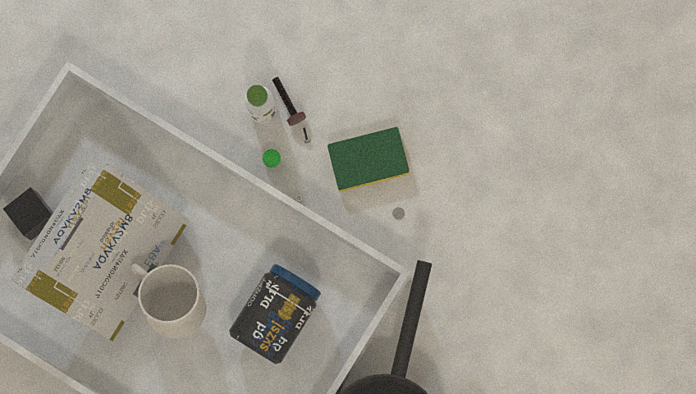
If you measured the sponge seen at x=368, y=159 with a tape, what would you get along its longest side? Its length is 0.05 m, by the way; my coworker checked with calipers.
0.05 m.
